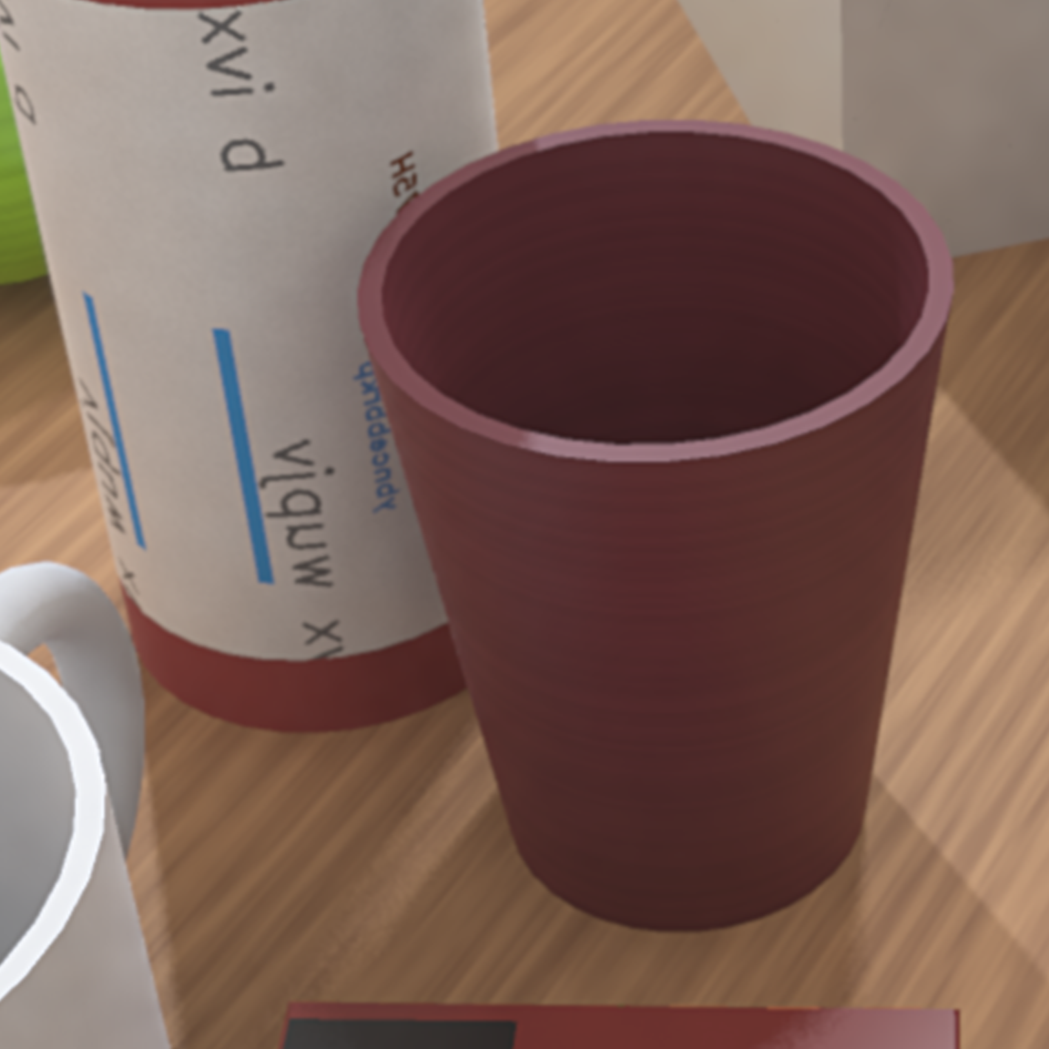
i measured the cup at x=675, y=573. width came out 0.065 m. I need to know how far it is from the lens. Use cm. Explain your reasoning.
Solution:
Physical size = 6.5 cm, as given
Opposite edges: (440, 590), (925, 446)
Size in pixels = sqrt((925 - 440)^2 + (590 - 446)^2) = 506 px
Focal length: about 2910 px
Distance = focal length * physical size / size in pixels = 2910 * 6.5 / 506 = 37.4 cm
